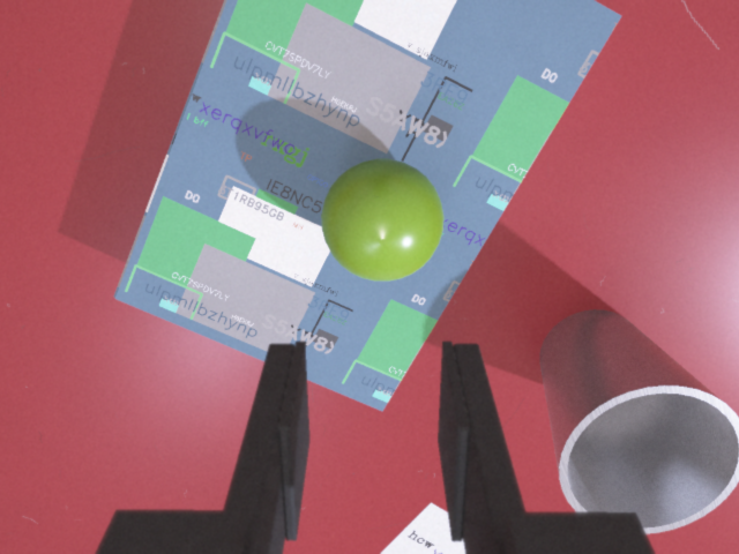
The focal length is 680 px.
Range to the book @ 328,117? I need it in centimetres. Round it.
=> That's 24 cm.
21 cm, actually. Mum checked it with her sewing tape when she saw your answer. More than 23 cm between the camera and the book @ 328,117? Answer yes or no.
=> No
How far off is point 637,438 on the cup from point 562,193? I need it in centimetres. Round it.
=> 10 cm
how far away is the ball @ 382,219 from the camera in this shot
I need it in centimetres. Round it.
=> The camera is 19 cm from the ball @ 382,219.
